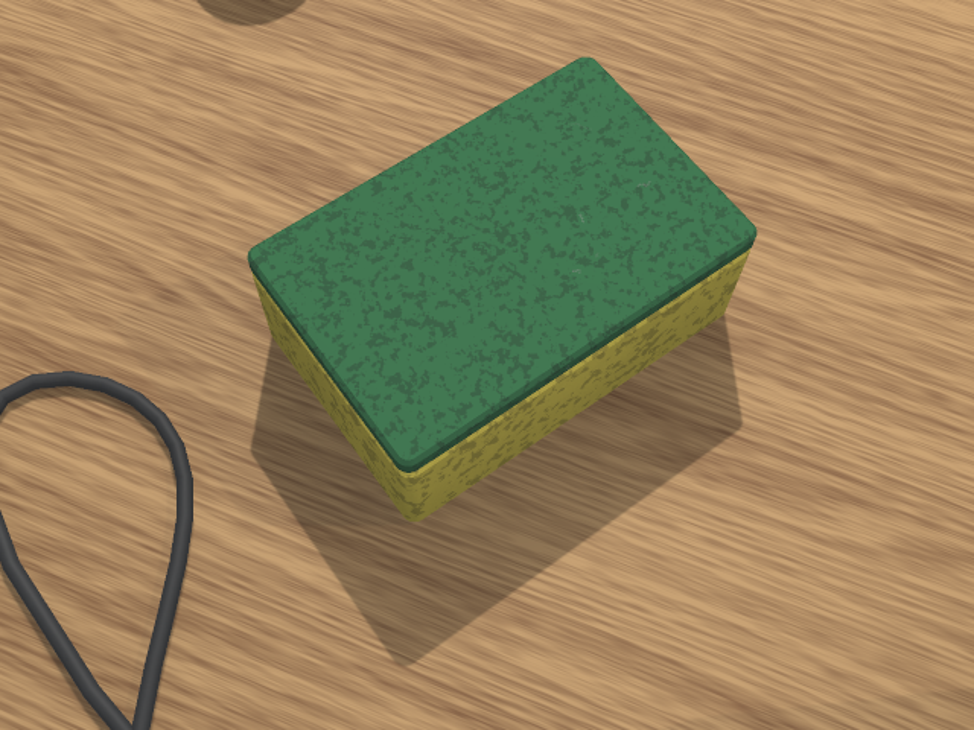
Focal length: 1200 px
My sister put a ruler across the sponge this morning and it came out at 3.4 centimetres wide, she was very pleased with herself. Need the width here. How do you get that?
True span ≈ 3.4 cm, as given
So the width is 3.4 cm.
